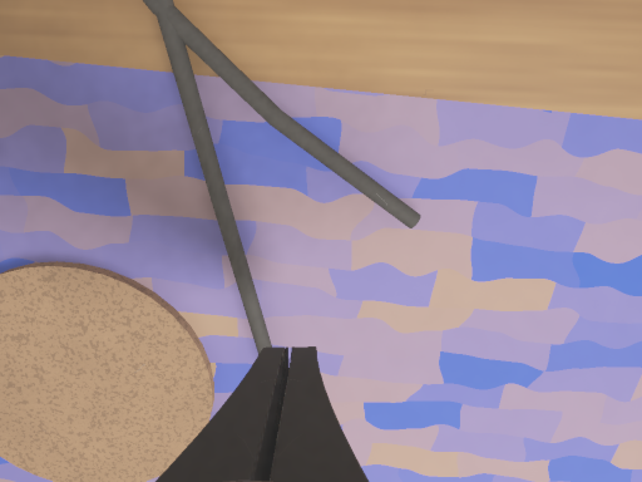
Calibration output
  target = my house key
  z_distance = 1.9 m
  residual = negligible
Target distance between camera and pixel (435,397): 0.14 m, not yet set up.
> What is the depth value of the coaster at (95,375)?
0.16 m
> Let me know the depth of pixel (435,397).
0.17 m
